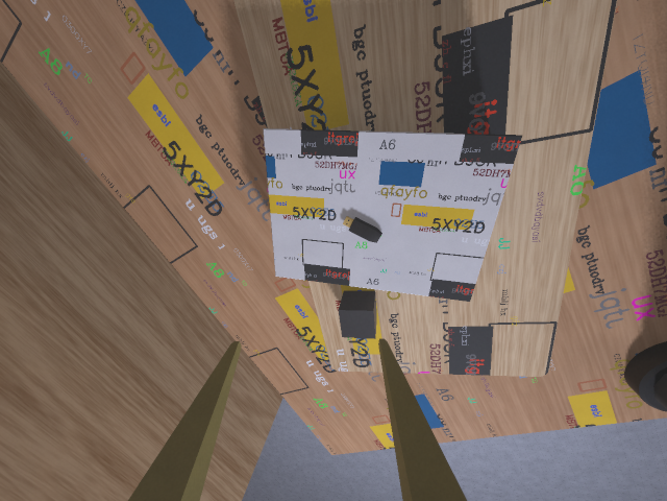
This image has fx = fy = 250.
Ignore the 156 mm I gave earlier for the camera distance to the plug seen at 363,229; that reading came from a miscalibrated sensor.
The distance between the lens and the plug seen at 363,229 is 209 mm.
